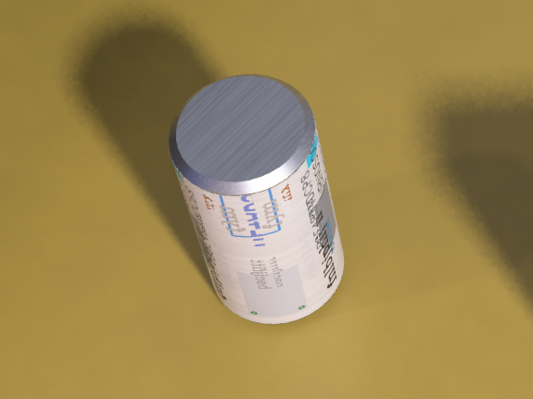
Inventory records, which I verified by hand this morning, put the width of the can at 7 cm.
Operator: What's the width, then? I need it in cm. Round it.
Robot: 7 cm.
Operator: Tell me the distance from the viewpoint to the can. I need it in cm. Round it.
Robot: Approx. 92 cm.
